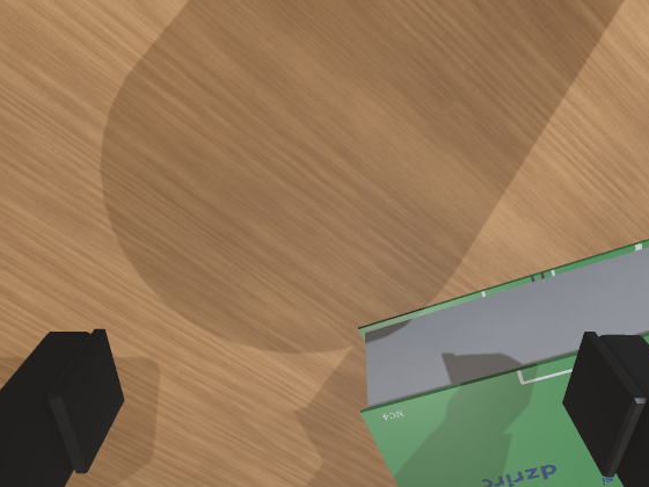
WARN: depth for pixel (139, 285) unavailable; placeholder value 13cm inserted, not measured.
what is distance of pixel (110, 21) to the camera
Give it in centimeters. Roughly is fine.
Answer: 11
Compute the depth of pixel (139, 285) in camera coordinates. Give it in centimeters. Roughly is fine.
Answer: 15
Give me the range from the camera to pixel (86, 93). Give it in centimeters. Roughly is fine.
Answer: 12
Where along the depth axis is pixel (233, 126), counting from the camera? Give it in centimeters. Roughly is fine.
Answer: 12
